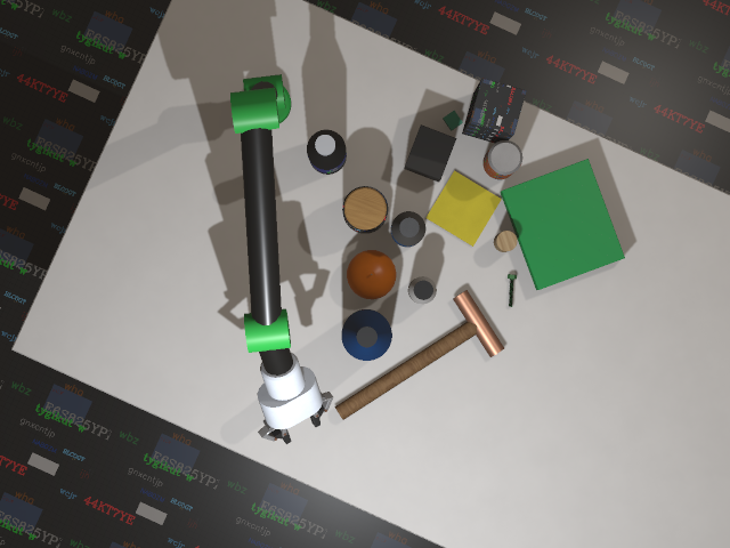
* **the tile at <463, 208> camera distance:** 3.18 m.
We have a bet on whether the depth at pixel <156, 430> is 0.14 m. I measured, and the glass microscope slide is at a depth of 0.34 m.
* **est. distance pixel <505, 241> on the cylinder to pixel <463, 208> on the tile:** 0.11 m.
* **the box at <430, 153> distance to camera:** 3.12 m.
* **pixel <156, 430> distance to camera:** 3.96 m.
